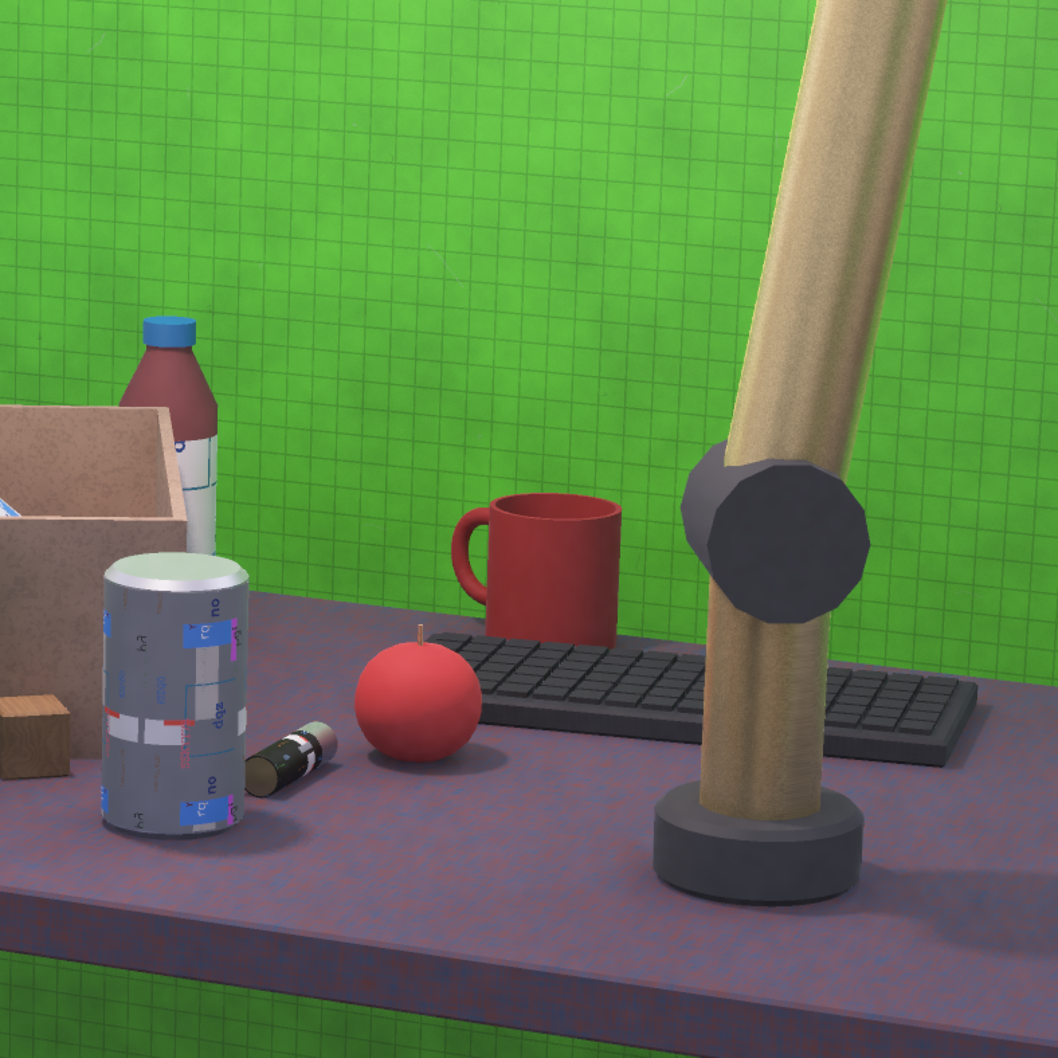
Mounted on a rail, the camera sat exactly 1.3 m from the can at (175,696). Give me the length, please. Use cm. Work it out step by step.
Depth ≈ 130.0 cm (given)
Endpoints: (171, 839), (177, 554)
Size in pixels = sqrt((177 - 171)^2 + (839 - 554)^2) = 285 px
Focal length ≈ 3960 px
Real size = depth * size in pixels / focal length = 130.0 * 285 / 3960 = 9.4 cm
